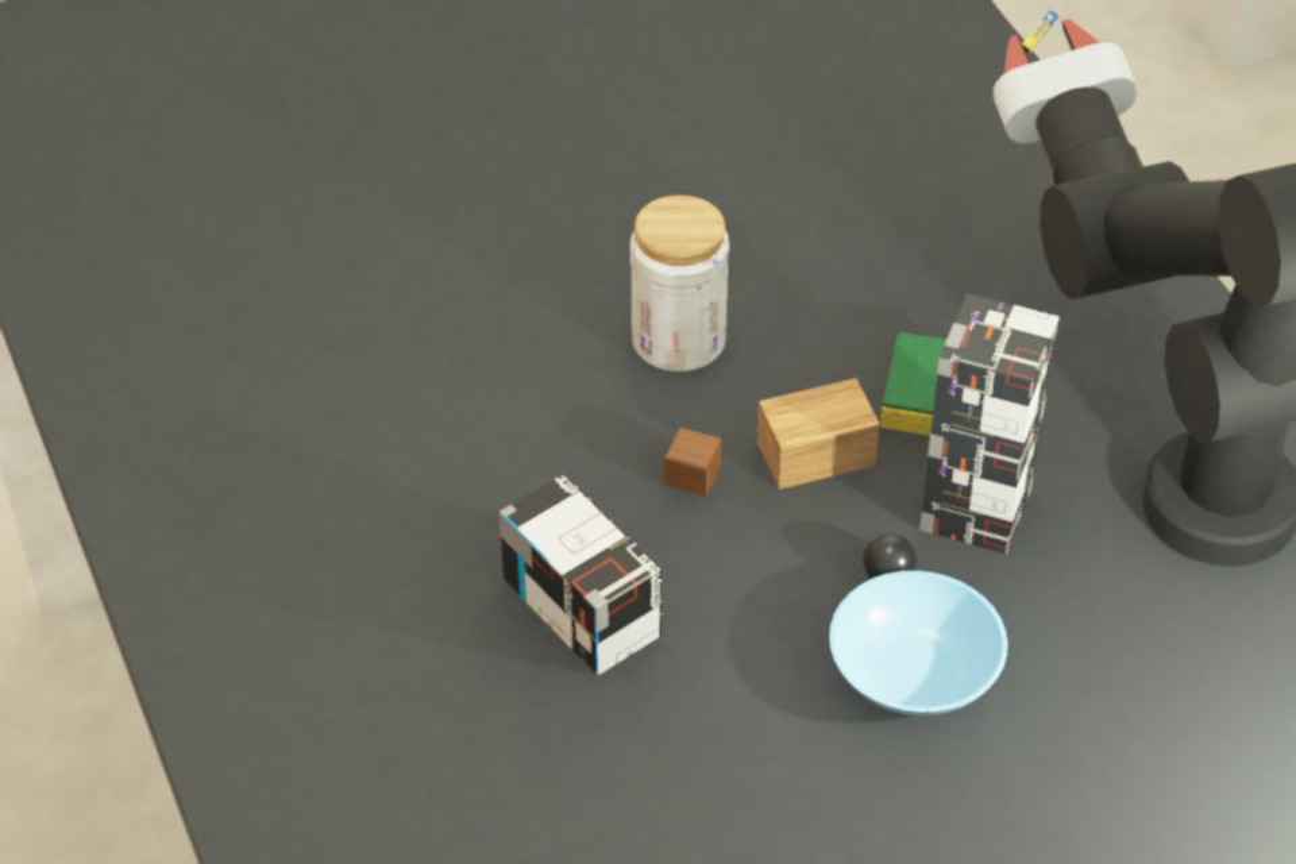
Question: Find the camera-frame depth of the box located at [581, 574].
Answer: 6.7 feet

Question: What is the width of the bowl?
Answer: 0.4 feet

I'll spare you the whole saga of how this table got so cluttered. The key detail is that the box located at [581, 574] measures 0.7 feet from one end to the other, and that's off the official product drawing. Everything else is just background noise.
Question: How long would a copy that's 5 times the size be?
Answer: 3.5 feet

